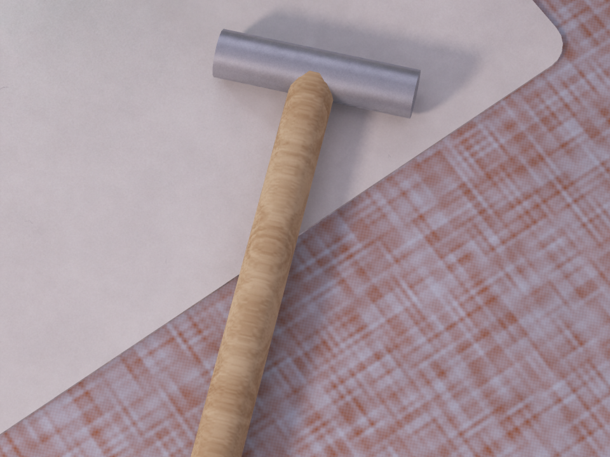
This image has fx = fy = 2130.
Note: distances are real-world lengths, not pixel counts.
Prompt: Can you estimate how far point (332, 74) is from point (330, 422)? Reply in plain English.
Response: I get 18.9 cm.

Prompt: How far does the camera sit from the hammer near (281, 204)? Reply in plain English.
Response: Depth: 111.7 cm.

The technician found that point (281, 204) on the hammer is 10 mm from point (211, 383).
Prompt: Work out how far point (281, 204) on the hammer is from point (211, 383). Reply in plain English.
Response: Roughly 10.3 cm. The 10 mm figure must have the wrong number or unit.

